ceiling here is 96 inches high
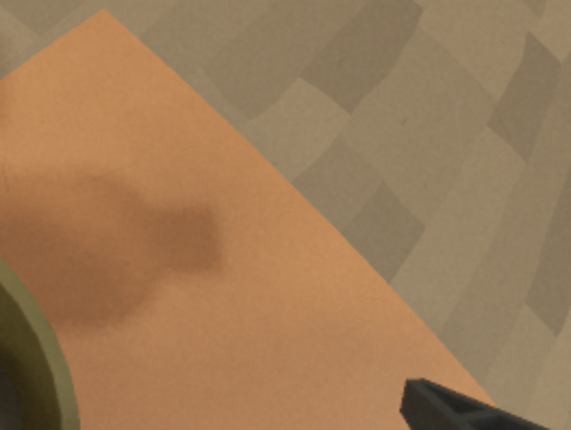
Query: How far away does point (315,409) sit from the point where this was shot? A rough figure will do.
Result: I'd estimate 9 inches.
